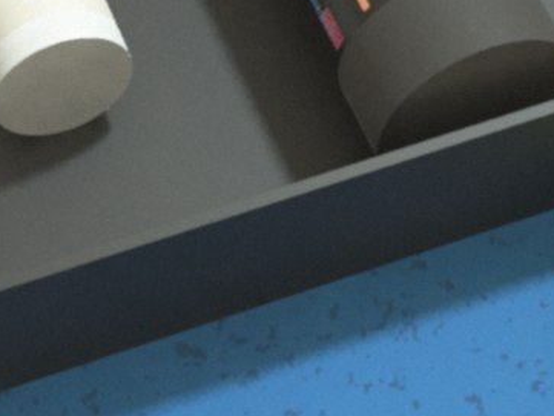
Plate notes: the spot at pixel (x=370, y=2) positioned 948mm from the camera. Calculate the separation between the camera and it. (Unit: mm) 948mm
